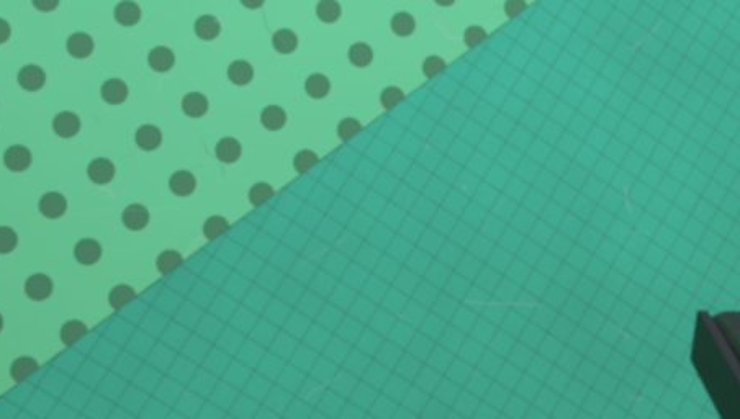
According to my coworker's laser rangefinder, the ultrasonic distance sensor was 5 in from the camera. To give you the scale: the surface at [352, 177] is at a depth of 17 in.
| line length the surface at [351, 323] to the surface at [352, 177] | 2 in |
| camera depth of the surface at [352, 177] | 17 in |
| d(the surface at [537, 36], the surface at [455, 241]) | 4 in |
